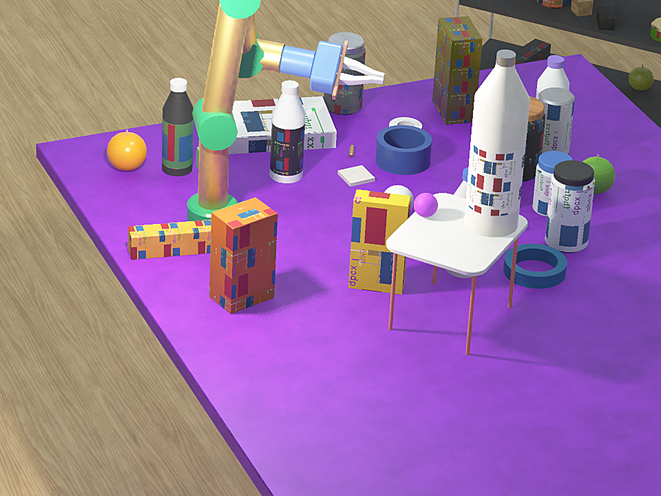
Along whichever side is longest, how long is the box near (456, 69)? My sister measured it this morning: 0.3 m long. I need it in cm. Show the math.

Physical span = 30.0 cm (as stated)
There's nothing to calculate: the length is 30.0 cm.
